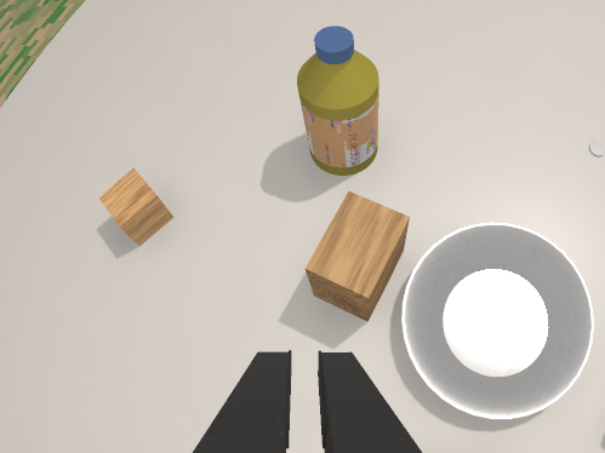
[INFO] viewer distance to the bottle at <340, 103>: 38.2cm
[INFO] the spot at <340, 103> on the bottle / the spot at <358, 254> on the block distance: 11.9cm
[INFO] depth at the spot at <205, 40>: 58.4cm
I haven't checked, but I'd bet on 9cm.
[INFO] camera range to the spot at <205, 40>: 58.4cm
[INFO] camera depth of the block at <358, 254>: 36.7cm
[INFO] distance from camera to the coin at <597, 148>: 45.6cm
